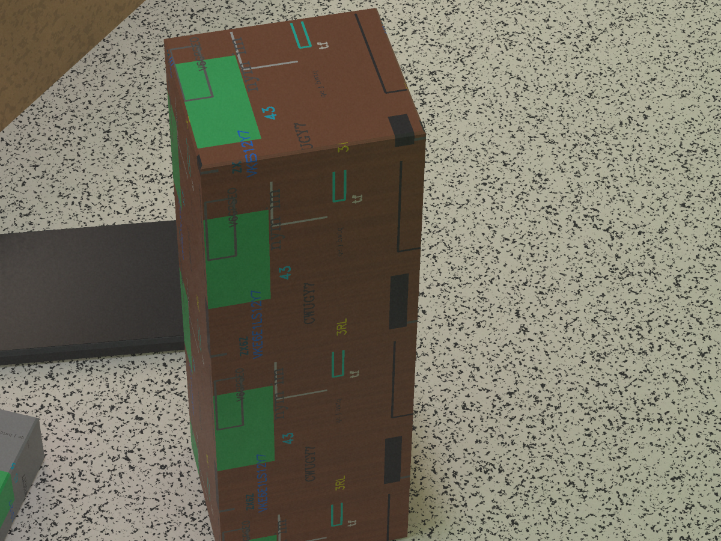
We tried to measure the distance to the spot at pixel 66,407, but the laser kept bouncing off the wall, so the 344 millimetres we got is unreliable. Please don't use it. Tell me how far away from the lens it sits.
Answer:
871 millimetres
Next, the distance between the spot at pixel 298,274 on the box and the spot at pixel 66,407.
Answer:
197 millimetres
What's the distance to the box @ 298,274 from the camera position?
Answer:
708 millimetres
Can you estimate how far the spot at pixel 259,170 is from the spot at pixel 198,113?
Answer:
29 millimetres
